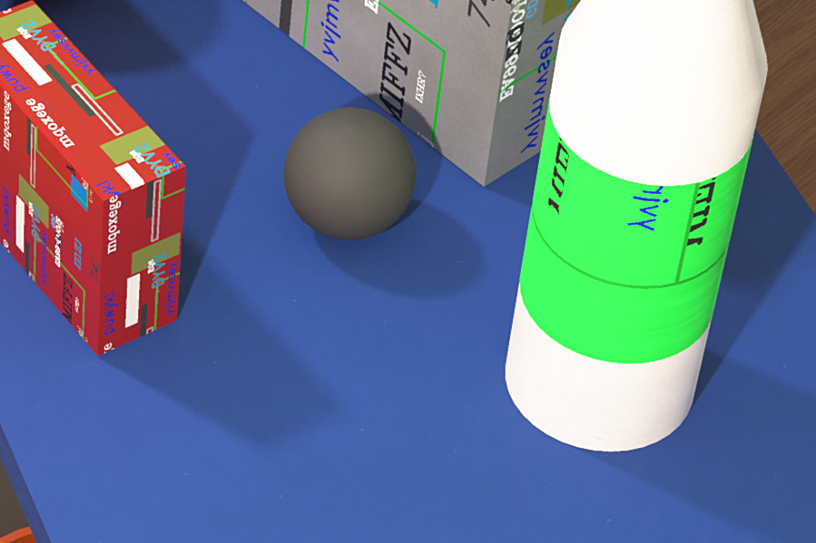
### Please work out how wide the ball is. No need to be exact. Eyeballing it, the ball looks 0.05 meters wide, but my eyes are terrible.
0.04 meters

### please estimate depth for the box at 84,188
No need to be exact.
0.96 meters

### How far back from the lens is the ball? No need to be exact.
1.02 meters

